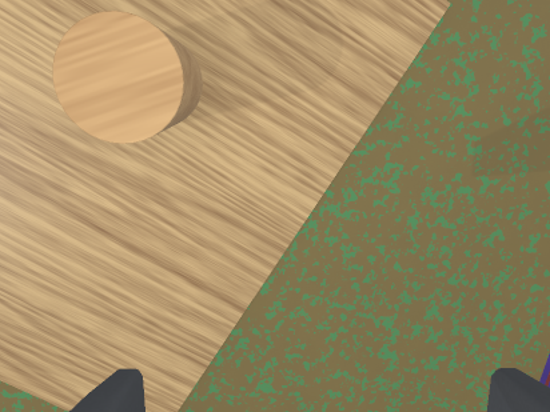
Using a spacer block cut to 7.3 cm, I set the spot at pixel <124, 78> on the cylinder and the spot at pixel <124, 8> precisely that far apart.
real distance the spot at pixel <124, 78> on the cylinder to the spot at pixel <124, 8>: 7.3 cm.
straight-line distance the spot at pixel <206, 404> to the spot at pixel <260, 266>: 8.8 cm.
